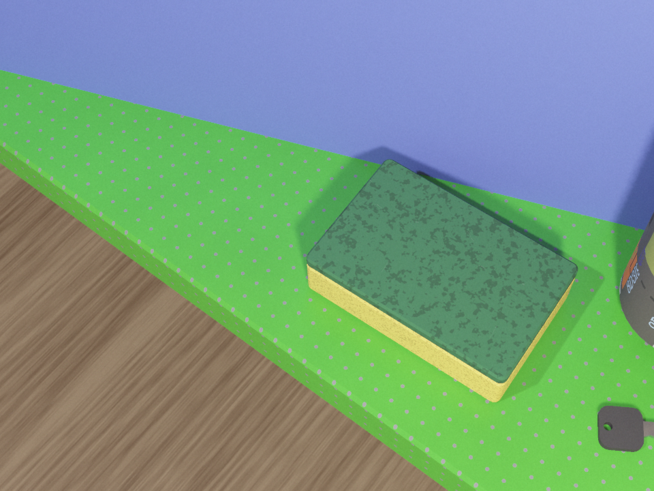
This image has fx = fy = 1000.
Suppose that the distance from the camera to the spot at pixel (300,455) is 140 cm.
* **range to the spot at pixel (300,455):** 140 cm
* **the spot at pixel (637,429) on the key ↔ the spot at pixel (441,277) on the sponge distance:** 12.2 cm
